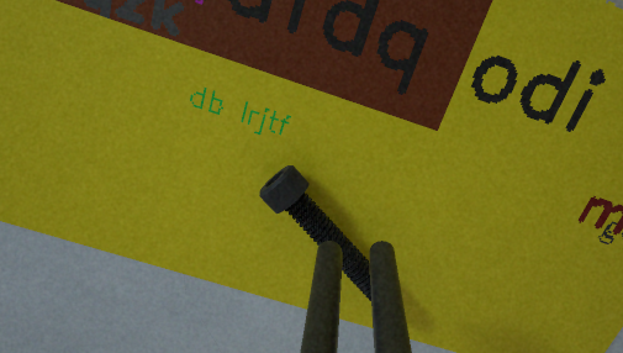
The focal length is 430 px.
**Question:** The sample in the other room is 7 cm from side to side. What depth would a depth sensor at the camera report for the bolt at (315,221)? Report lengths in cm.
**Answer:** Roughly 14.7 cm.

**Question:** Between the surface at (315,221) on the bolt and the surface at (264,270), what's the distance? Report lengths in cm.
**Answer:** Roughly 3.6 cm in a straight line.

